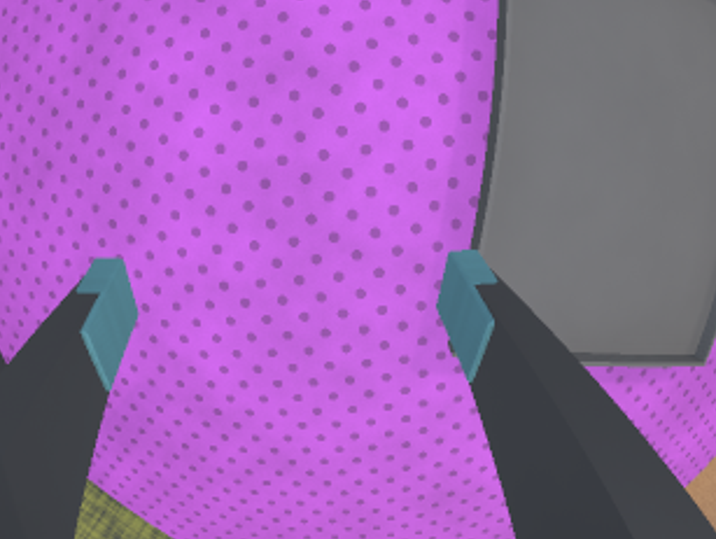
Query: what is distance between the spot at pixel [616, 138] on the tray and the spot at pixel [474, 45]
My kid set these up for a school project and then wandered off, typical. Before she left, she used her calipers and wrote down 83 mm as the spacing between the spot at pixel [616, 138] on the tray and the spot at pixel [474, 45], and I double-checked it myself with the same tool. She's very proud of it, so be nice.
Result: 83 mm
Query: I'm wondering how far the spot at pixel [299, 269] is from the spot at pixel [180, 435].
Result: roughly 129 mm
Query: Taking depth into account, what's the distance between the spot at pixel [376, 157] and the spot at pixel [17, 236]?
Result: roughly 208 mm
